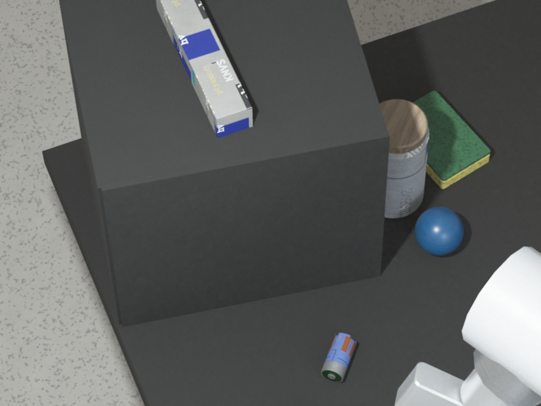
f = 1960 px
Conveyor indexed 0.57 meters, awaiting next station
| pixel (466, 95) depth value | 2.42 meters |
